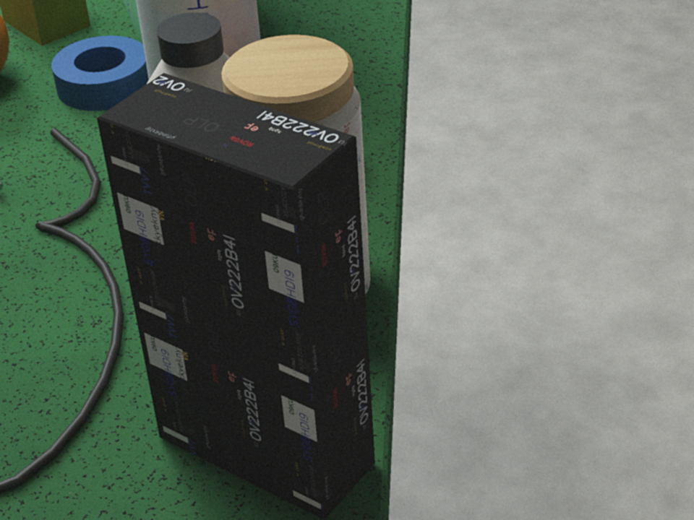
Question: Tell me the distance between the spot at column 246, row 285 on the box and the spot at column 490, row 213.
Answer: approximately 145.3 cm

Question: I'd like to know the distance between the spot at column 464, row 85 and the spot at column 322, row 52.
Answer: approximately 163.1 cm

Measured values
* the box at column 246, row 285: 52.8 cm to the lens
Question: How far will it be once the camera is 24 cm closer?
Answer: 28.8 cm

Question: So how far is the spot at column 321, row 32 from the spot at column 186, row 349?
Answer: approximately 41.1 cm

